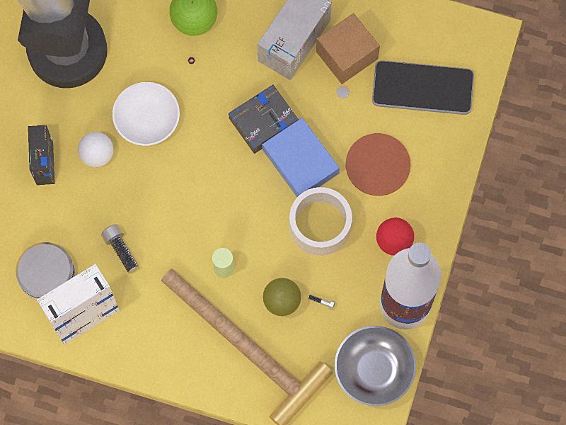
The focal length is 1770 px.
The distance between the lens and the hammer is 2.6 m.
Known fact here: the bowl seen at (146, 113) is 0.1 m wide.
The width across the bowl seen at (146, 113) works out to 0.1 m.
